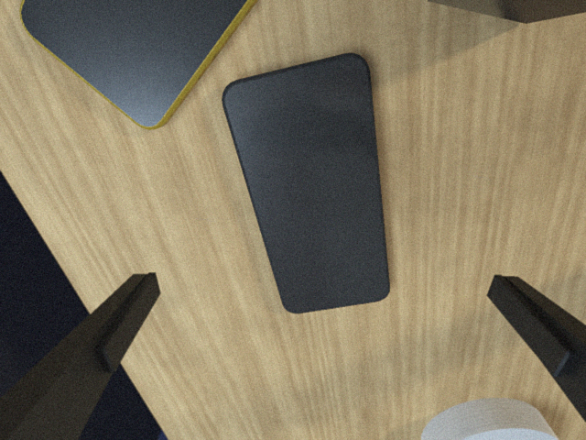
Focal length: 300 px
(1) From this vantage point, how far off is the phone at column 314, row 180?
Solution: roughly 16 cm
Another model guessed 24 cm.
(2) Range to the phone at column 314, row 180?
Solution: roughly 16 cm
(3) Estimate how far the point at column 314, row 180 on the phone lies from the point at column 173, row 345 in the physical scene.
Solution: roughly 16.9 cm
